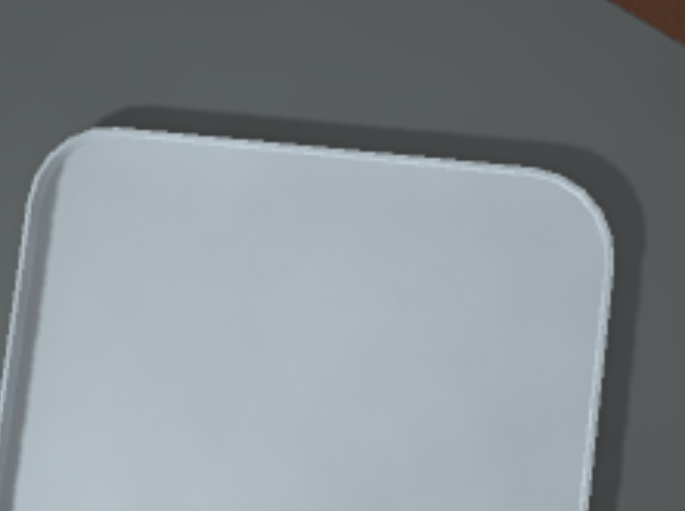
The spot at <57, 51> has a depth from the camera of 35.8 centimetres.
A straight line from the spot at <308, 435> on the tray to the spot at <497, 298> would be 10 centimetres long.
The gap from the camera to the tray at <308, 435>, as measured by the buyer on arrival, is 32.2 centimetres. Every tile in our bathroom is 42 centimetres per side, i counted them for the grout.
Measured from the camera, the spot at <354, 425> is 31.9 centimetres away.
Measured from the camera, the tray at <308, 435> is 32.2 centimetres away.
